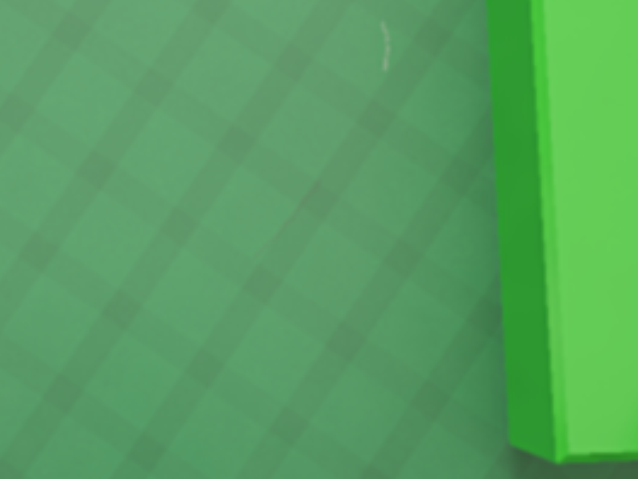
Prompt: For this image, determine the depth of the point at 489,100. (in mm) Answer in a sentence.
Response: The distance from the camera to the point at 489,100 is 174 millimeters.

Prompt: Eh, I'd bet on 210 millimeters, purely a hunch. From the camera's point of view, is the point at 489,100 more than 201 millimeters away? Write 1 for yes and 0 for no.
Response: 0

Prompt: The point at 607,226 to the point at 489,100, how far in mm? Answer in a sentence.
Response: The vector from the point at 607,226 to the point at 489,100 has a length of 32 millimeters.

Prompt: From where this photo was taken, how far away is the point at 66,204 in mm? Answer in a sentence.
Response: The camera sees the point at 66,204 at a depth of 167 millimeters.

